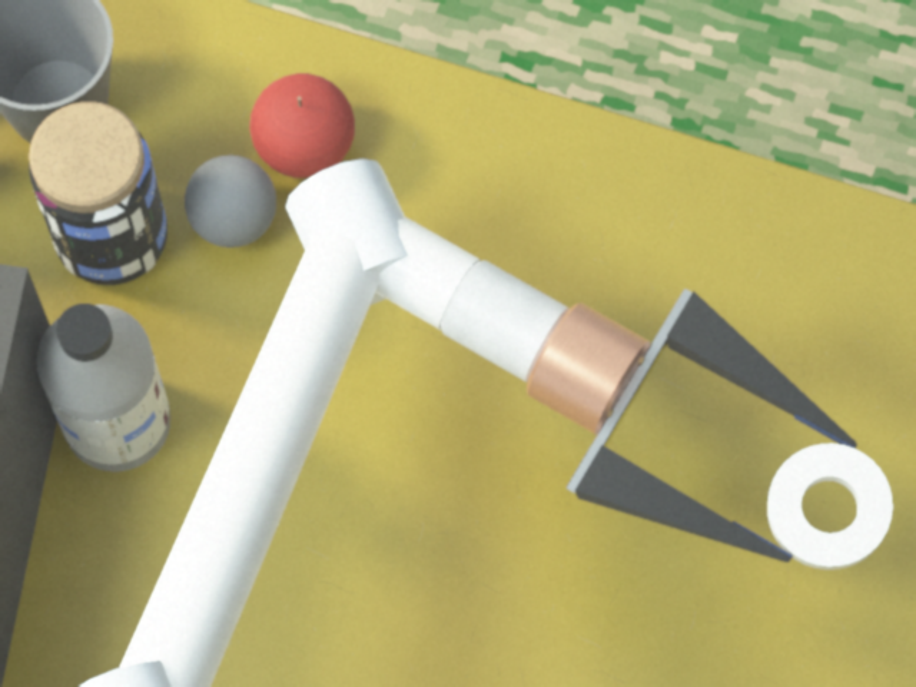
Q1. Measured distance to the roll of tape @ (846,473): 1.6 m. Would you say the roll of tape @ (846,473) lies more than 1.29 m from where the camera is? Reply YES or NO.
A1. YES

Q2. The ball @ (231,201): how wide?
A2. 0.06 m

